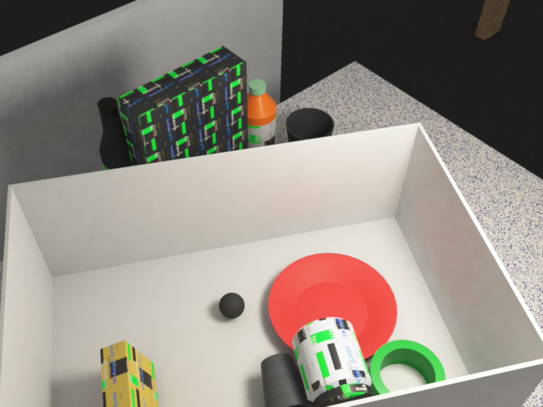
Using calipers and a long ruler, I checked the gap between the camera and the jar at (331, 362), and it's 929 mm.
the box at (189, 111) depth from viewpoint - 1113 mm
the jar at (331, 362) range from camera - 929 mm
